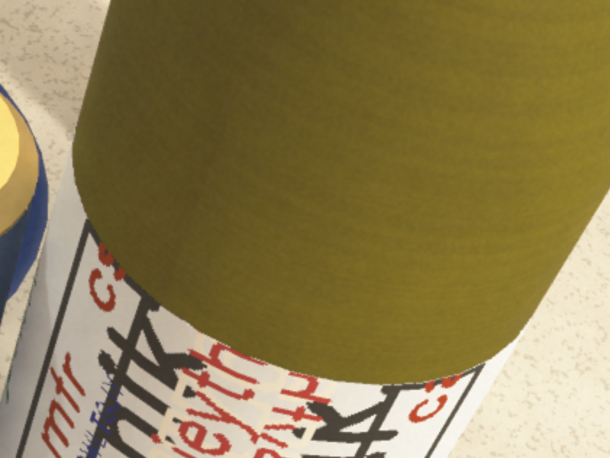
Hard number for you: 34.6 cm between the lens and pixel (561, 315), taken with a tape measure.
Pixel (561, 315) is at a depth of 34.6 cm.
